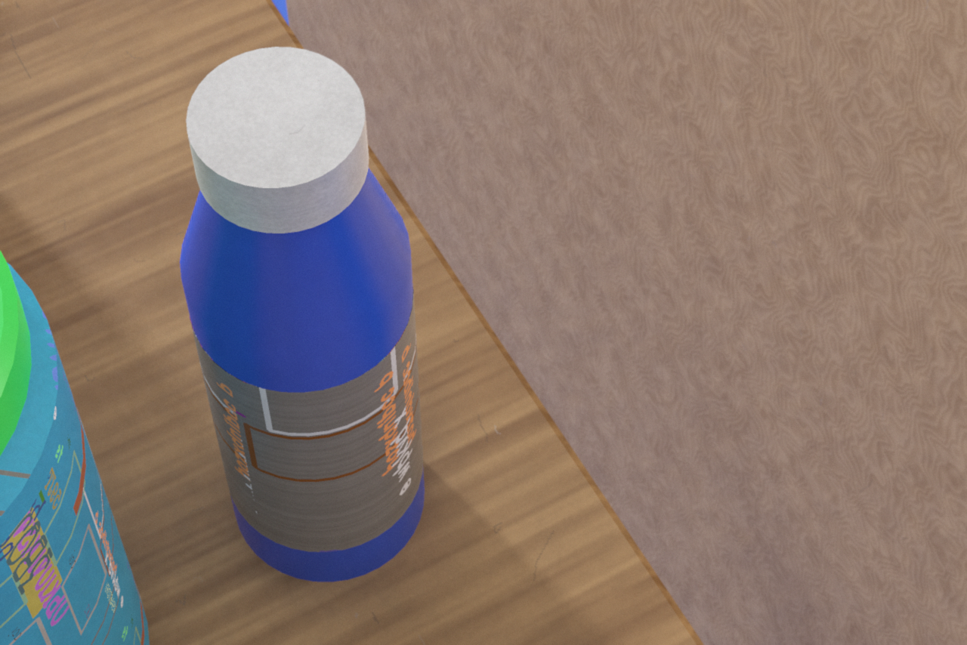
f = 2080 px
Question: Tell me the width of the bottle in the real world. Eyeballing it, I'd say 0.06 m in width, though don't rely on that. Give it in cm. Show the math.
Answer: Depth ~ 38.6 cm
Opposite edges: (191, 322), (414, 306)
Apparent size = sqrt((414 - 191)**2 + (322 - 306)**2) = 224 px
True size = depth * apparent size / focal length = 38.6 * 224 / 2080 = 4.2 cm
